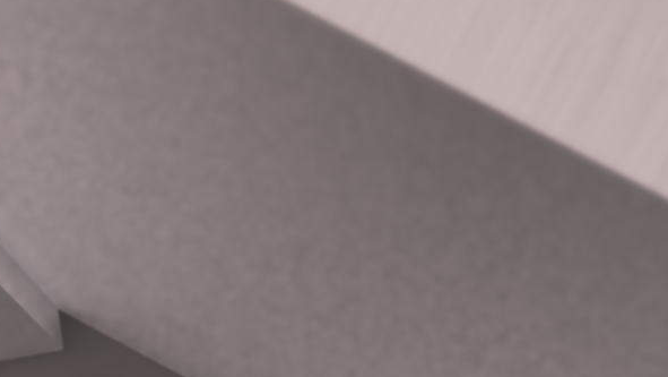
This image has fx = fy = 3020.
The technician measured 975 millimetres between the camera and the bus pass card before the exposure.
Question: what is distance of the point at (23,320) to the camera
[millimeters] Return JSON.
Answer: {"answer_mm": 627}

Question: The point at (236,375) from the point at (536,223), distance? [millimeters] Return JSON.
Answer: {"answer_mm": 328}

